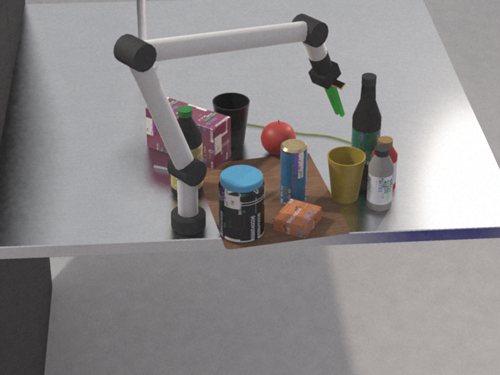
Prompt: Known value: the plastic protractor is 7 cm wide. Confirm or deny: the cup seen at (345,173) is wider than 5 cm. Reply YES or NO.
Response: YES.

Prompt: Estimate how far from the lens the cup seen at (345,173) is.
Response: ~263 cm.

